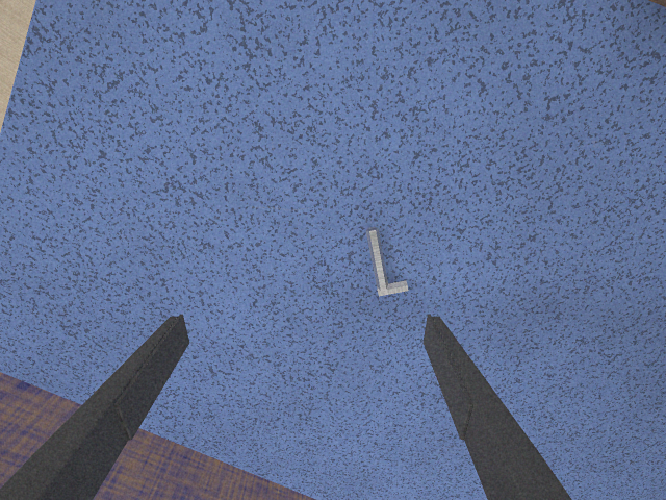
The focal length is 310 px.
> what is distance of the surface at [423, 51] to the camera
about 4.9 in
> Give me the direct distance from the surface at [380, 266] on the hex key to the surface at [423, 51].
about 3.7 in
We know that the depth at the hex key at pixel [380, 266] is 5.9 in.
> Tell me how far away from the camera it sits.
5.9 in
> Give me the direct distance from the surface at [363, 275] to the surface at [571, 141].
about 4.2 in
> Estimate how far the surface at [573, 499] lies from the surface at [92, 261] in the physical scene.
about 14.7 in
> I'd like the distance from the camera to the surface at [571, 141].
about 5.1 in
